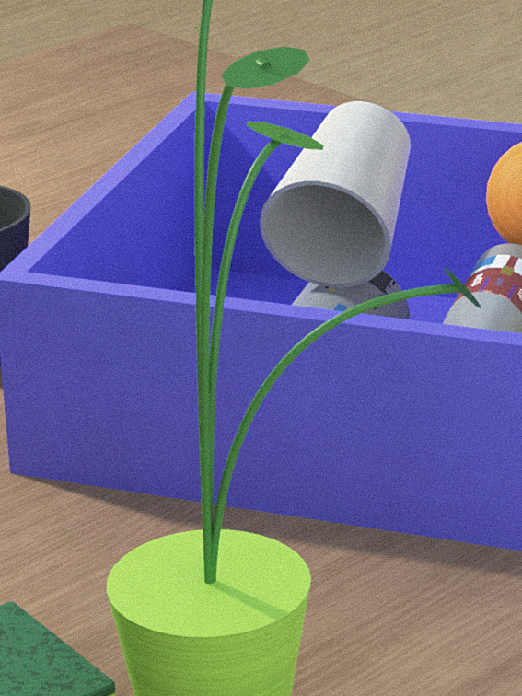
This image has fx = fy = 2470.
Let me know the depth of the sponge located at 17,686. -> Approximately 1154 mm
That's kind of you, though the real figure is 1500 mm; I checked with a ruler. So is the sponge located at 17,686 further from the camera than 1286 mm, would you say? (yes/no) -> Yes
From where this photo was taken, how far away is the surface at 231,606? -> Approximately 1431 mm
